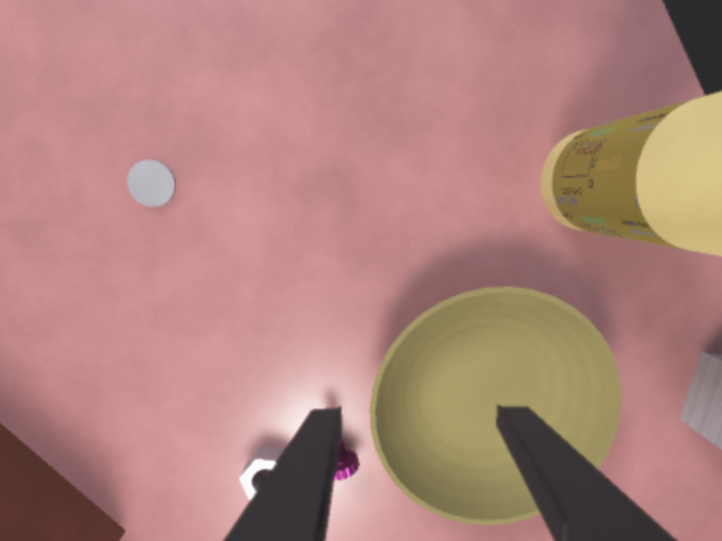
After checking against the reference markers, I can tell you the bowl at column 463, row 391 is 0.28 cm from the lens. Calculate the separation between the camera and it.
Roughly 25 cm. The 0.28 cm figure must have the wrong number or unit.
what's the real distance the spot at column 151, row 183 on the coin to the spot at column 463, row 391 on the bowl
20.4 cm
